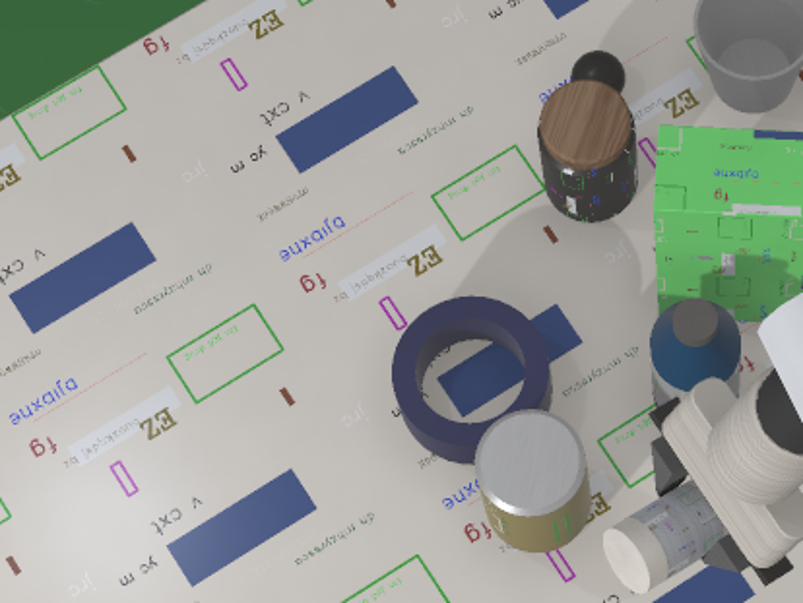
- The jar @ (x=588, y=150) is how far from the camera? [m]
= 2.07
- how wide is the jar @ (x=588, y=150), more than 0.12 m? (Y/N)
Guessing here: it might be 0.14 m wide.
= N
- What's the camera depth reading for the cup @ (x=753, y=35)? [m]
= 2.22
